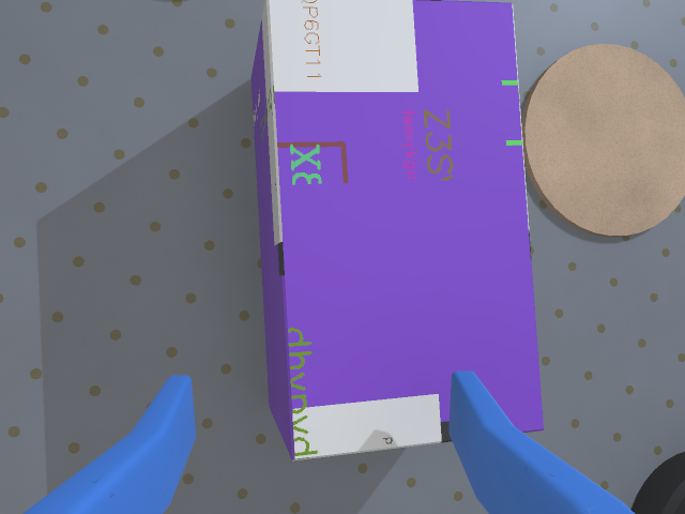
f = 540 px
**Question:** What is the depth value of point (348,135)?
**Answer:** 17.8 cm

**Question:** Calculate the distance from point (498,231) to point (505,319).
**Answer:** 3 cm

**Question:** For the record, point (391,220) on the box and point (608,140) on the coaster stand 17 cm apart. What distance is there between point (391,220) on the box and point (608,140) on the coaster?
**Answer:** 17 cm

